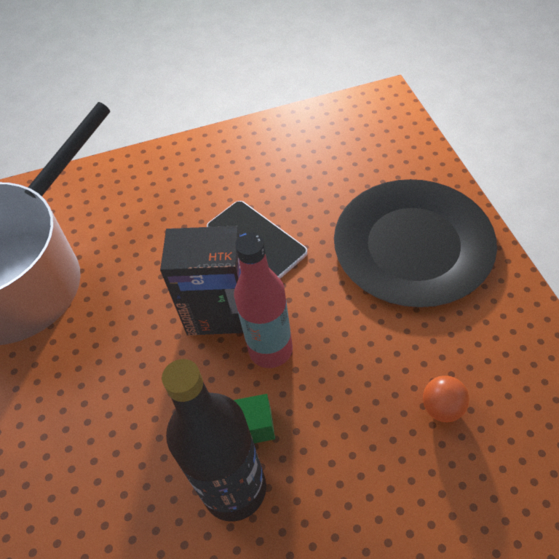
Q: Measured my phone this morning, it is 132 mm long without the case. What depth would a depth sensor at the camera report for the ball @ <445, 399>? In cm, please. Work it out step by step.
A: Physical size ≈ 5.5 cm
Edge pixels: (429, 382), (462, 415)
Size in the image = √((462 − 429)² + (415 − 382)²) = 47 px
Focal length ≈ 630 px
Depth = focal length × physical size / size in the image = 630 × 5.5 / 47 = 73.7 cm
